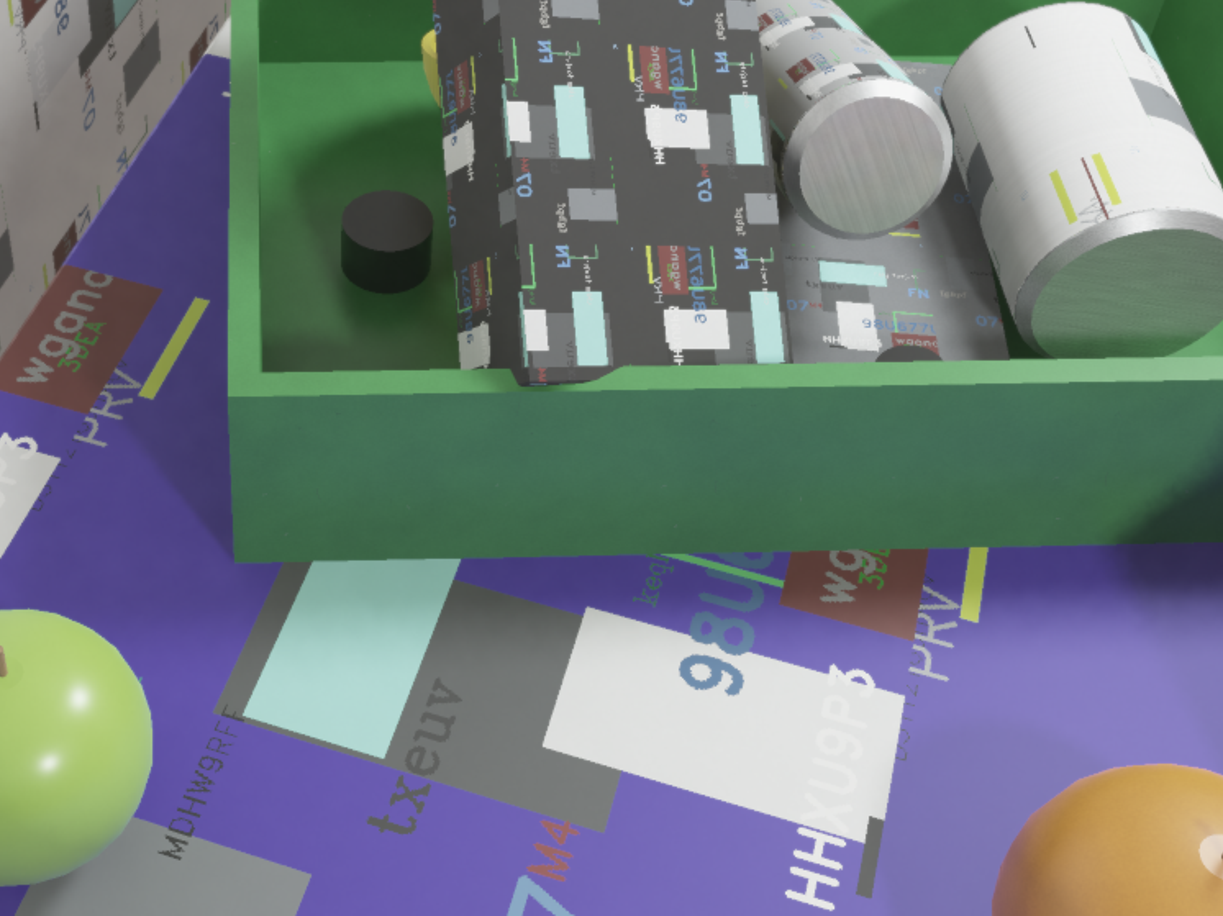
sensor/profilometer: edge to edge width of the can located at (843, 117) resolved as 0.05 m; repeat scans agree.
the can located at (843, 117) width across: 0.05 m
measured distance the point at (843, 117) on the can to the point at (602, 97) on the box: 0.08 m
